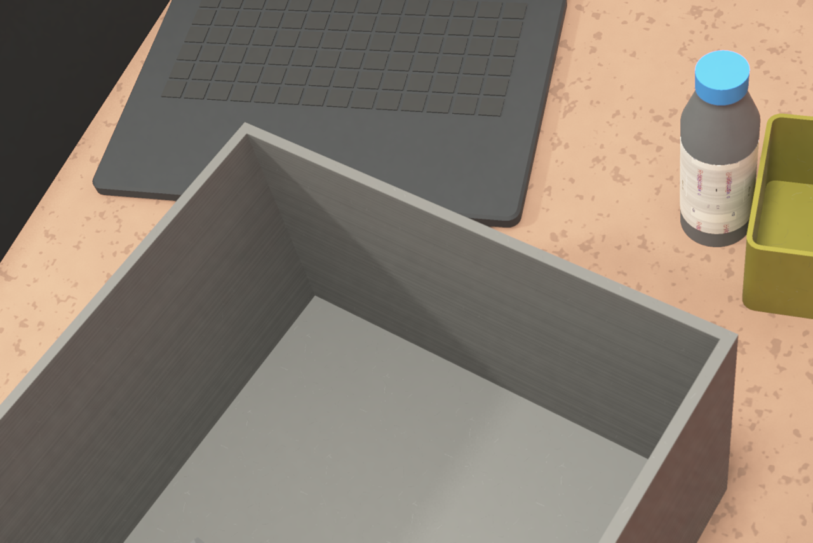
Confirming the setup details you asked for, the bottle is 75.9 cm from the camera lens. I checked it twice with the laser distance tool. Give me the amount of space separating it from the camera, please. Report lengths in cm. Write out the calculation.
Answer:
Depth = 75.9 cm (your figure)
No estimate is needed, so the answer is 75.9 cm.
